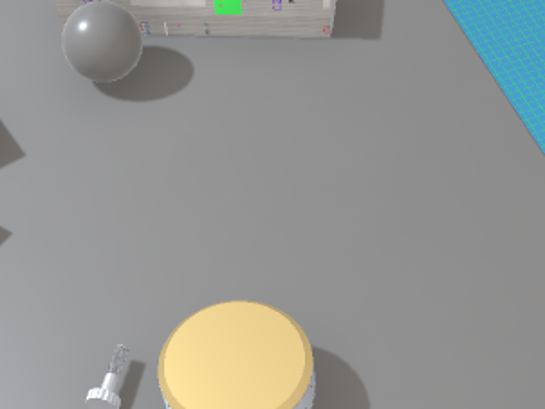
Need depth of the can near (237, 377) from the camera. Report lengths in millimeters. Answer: 595 millimeters
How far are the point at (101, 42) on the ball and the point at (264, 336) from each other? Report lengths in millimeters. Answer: 262 millimeters
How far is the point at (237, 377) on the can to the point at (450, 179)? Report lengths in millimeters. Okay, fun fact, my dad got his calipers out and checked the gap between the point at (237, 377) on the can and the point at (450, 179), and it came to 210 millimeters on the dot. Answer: 210 millimeters
